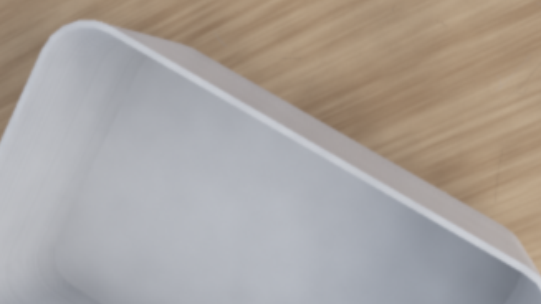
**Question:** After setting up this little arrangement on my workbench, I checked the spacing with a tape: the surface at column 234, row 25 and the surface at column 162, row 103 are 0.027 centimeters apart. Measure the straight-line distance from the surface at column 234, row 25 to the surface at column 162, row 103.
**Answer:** It looks closer to 5 centimeters, so I'd double-check that 0.027 centimeters.

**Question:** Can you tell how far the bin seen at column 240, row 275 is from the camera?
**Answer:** About 34.5 centimeters

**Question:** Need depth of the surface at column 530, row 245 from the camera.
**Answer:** About 31.7 centimeters

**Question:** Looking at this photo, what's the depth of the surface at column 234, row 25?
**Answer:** About 34.2 centimeters

